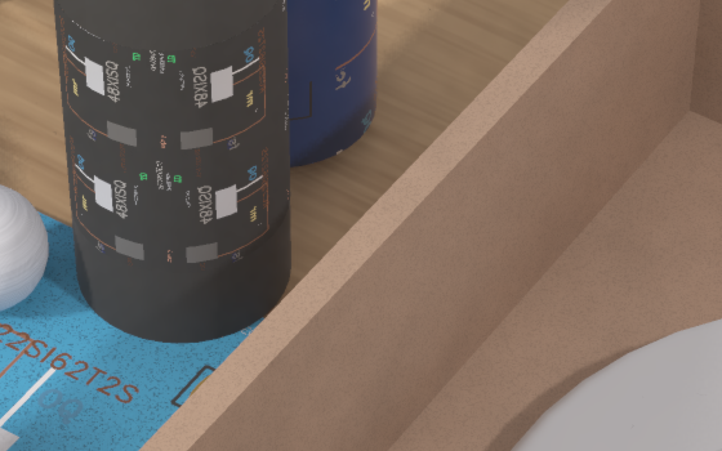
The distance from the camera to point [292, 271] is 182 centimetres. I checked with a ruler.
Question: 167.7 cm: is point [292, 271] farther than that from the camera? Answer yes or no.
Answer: Yes.

